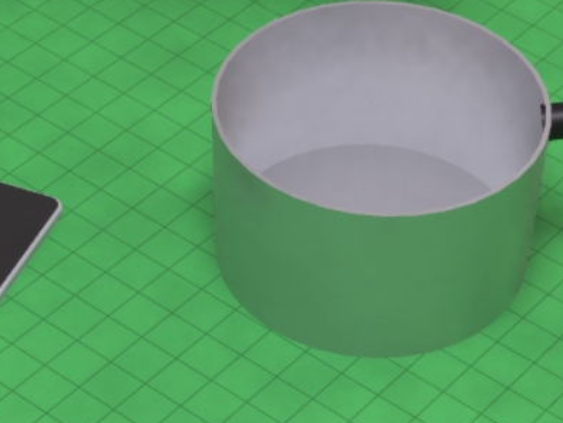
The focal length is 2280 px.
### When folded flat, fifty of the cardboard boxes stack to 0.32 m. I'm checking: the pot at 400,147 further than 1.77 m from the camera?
No.

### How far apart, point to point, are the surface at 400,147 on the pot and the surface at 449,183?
0.05 m.

